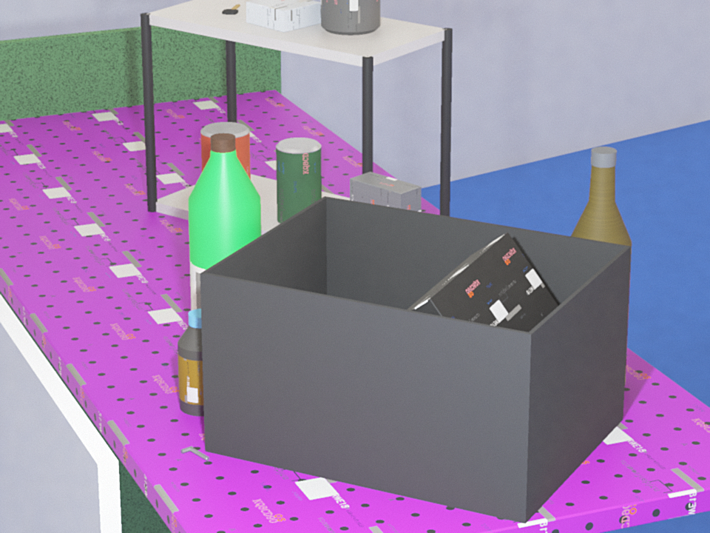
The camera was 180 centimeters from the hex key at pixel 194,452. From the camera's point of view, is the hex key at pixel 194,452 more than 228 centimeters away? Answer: no
